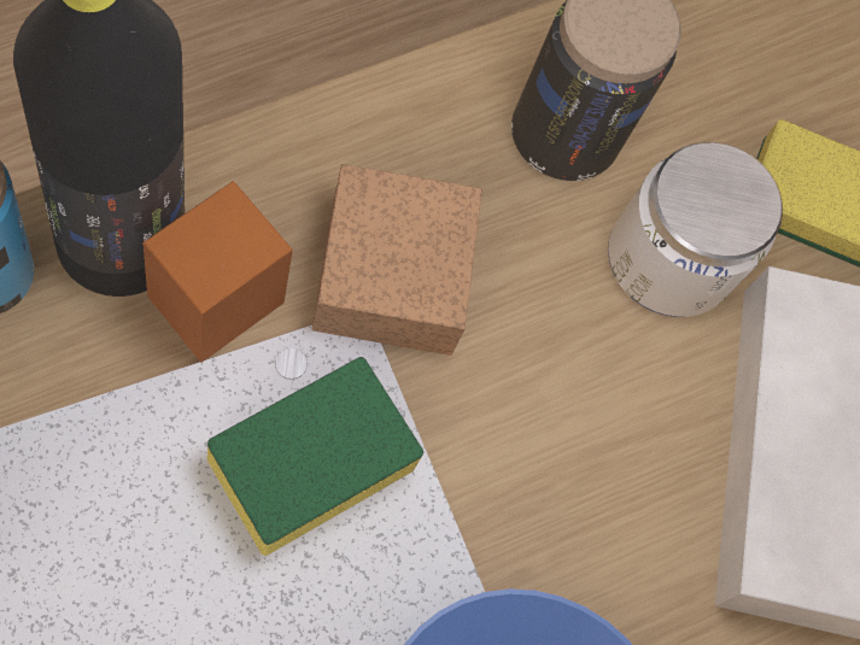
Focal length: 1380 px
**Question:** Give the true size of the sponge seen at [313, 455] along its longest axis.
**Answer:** 116 mm or so.

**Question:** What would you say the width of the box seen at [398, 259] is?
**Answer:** 93 mm

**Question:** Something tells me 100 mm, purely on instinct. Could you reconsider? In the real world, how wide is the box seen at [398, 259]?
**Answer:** That'd be about 93 mm.

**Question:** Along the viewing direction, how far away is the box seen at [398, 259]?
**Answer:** I'd say 882 mm.

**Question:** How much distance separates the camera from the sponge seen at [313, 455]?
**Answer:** Looks like 842 mm.

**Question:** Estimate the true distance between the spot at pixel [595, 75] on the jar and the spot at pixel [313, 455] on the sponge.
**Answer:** approx 290 mm

